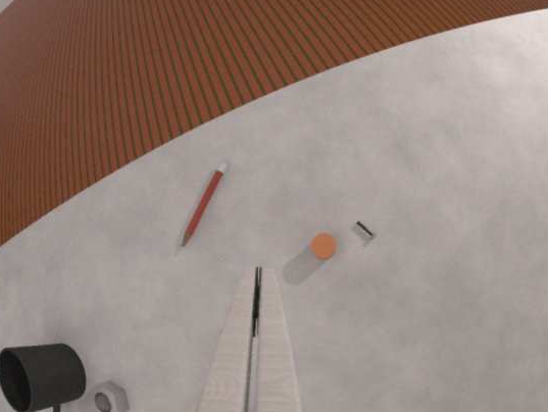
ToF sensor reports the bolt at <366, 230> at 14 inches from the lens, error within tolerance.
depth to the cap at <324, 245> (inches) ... 13
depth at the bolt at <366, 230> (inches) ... 14
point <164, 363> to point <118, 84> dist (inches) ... 77
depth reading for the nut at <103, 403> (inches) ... 14
